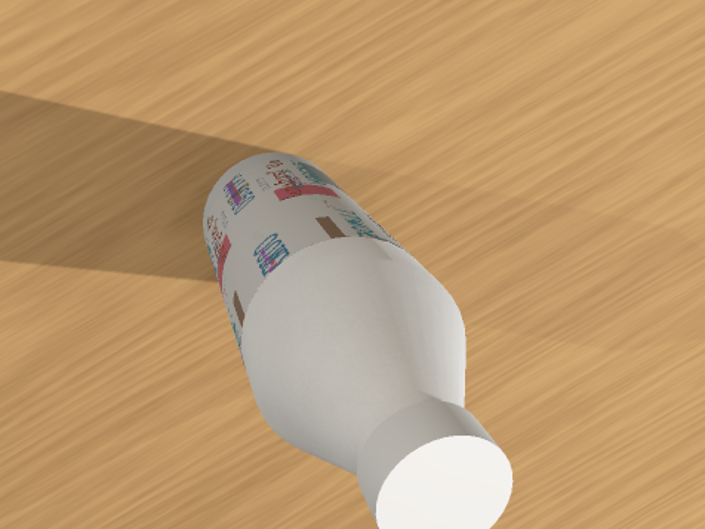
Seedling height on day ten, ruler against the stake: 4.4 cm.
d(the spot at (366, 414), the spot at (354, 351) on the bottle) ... 1.6 cm
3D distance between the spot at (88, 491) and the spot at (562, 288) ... 25.5 cm
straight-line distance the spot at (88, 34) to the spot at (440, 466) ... 21.2 cm
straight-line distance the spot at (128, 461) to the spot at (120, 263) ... 10.1 cm
